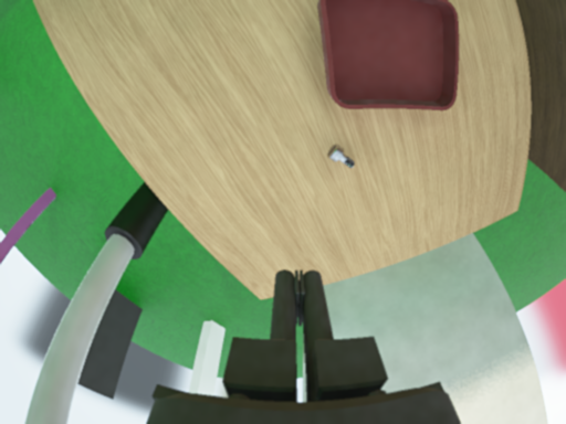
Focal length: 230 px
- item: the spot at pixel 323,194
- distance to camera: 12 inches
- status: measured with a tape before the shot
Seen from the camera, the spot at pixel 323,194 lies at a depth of 12 inches.
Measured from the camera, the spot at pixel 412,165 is 10.5 inches away.
